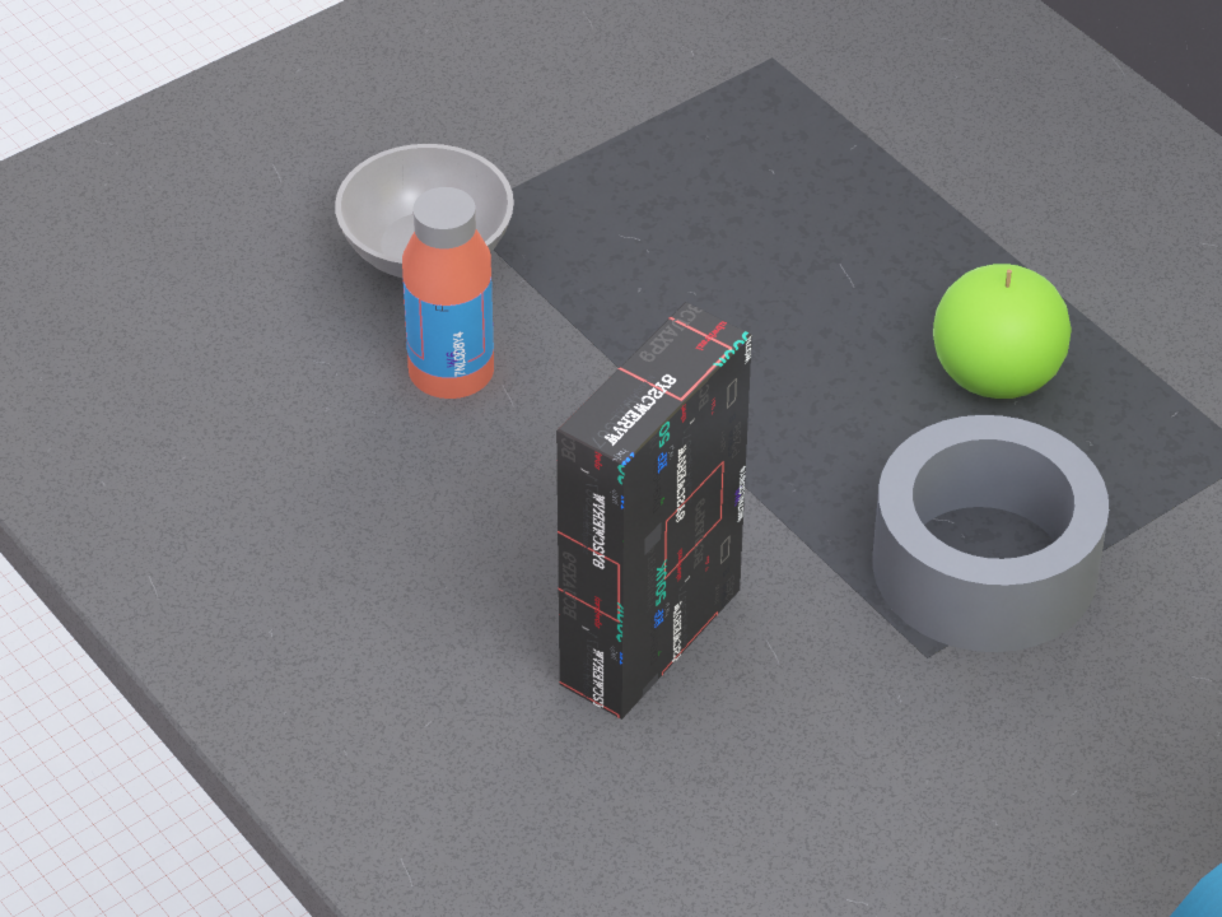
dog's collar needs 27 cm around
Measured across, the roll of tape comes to 11 cm.
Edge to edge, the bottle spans 4 cm.
